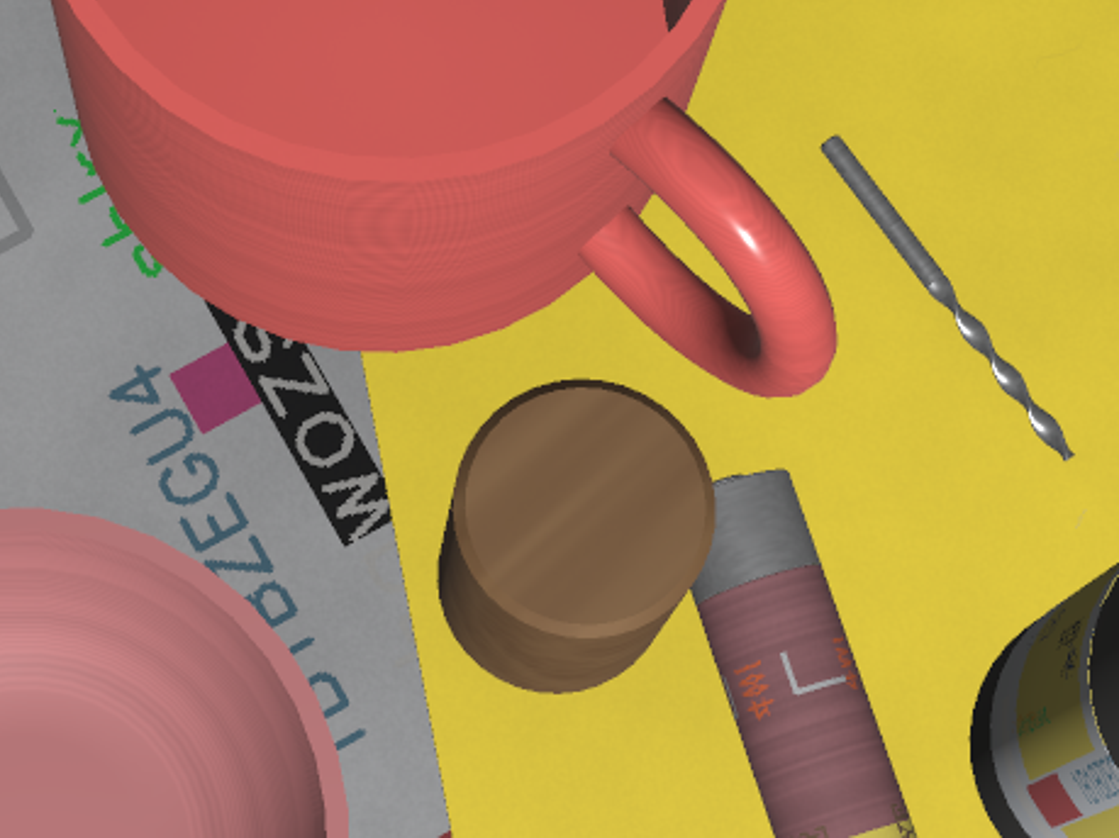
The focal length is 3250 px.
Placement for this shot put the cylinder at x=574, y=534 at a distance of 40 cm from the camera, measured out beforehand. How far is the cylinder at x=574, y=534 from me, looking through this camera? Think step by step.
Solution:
Depth: about 40.0 cm, as given
Answer: 40.0 cm
